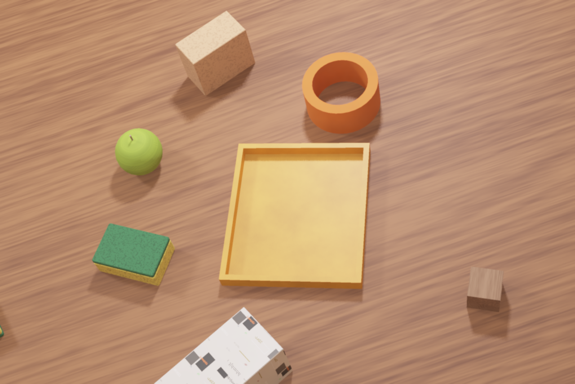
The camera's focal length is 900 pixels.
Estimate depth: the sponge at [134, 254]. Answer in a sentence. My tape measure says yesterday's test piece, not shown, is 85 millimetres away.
The sponge at [134, 254] sits about 1153 millimetres away.
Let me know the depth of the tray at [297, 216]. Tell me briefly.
Estimated at 1177 millimetres.
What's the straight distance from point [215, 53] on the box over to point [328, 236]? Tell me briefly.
Around 309 millimetres, point to point.
